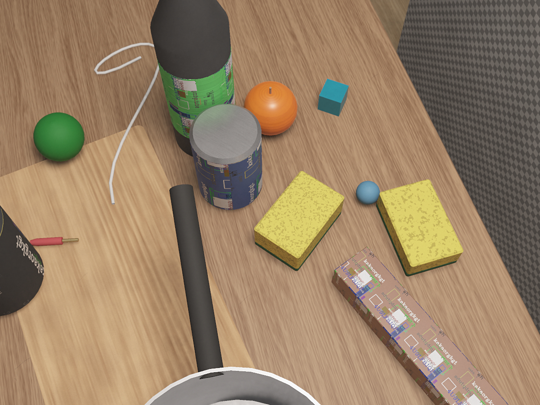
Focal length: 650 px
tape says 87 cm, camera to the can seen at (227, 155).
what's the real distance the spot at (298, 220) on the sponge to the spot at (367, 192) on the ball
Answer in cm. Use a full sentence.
In the real scene, the spot at (298, 220) on the sponge and the spot at (367, 192) on the ball are separated by 12.1 cm, point to point.
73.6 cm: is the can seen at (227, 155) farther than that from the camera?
Yes
